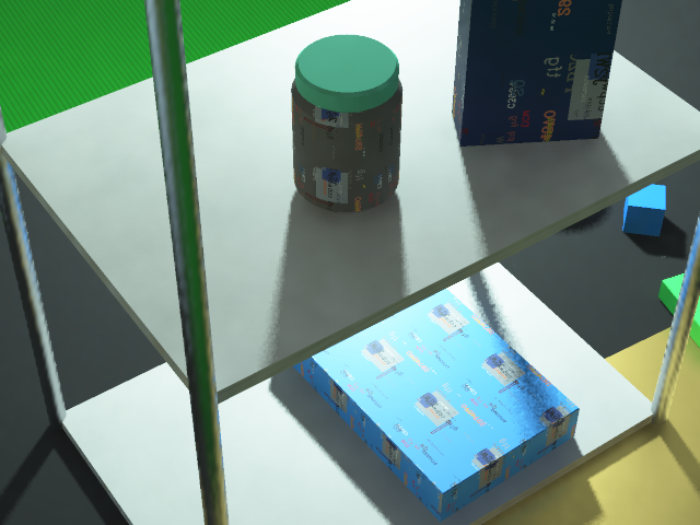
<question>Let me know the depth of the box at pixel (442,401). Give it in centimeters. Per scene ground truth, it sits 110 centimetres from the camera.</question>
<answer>110 centimetres</answer>
